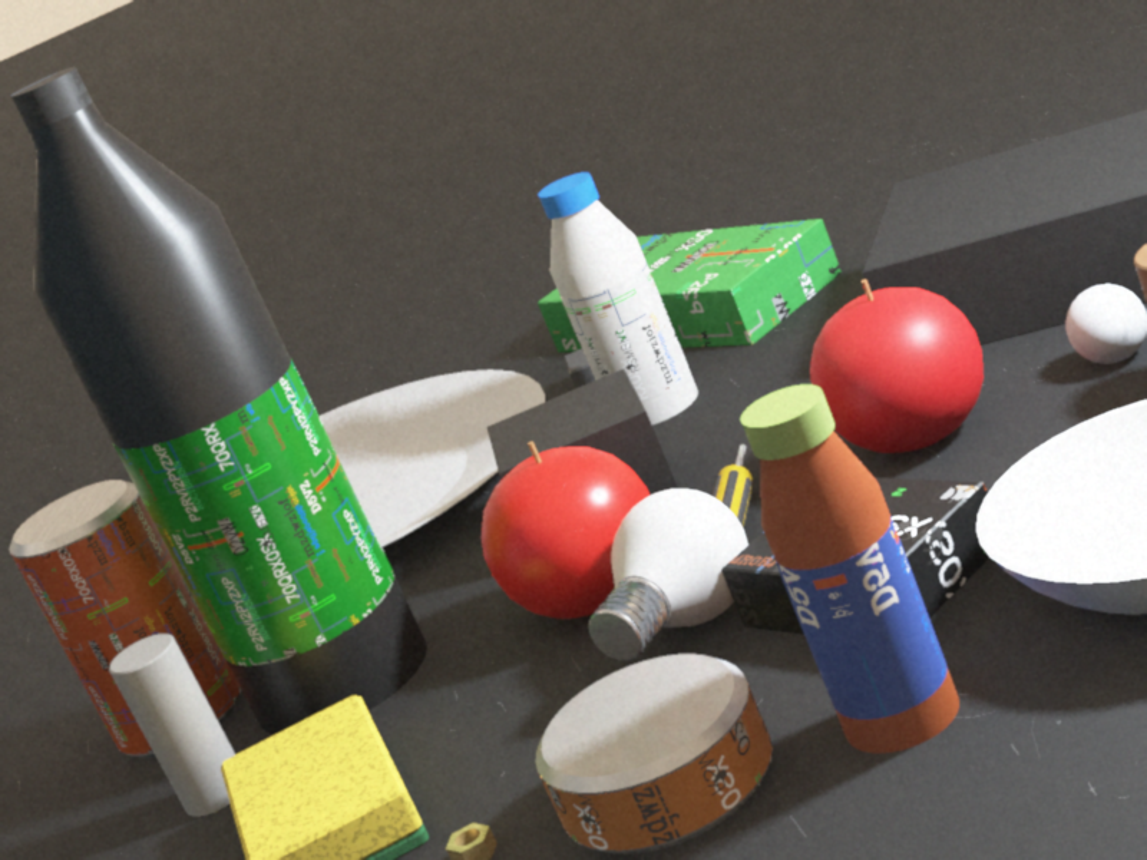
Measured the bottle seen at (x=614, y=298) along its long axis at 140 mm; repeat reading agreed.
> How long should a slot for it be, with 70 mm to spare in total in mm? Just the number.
210
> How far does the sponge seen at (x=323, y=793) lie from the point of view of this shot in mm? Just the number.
800
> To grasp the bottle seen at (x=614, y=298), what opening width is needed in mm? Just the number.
48
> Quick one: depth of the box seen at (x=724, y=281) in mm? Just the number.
1149
